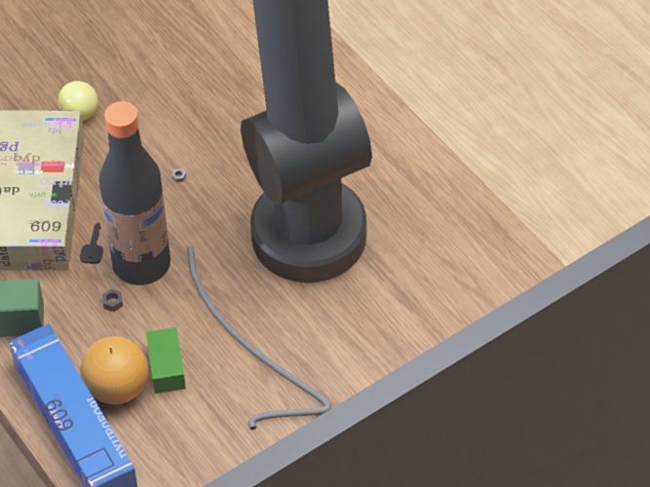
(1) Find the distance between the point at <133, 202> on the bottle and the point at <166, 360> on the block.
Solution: 0.5 feet
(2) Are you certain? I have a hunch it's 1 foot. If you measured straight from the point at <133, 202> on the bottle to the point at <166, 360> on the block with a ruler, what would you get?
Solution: 0.5 feet
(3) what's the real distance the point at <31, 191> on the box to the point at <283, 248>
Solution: 0.9 feet
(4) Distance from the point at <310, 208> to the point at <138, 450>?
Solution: 0.9 feet
